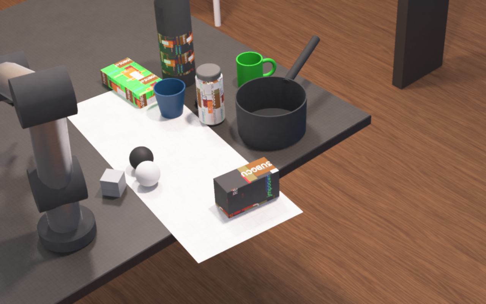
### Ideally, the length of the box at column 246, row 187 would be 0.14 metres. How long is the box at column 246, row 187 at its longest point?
0.15 metres.

